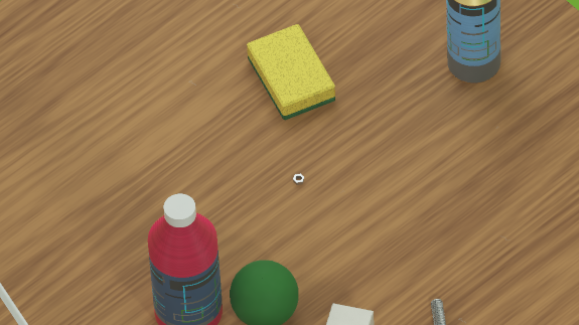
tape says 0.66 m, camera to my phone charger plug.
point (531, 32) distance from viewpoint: 5.53 m
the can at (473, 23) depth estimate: 5.41 m
